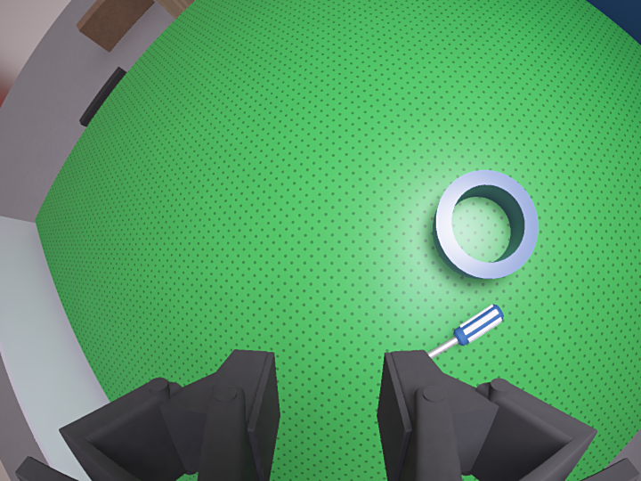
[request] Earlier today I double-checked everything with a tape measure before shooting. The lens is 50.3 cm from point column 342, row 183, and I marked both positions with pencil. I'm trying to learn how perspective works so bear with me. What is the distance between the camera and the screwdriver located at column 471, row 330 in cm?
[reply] about 39.7 cm
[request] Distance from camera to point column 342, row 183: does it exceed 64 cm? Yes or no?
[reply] no
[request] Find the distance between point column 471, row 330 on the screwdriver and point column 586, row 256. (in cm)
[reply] about 23 cm
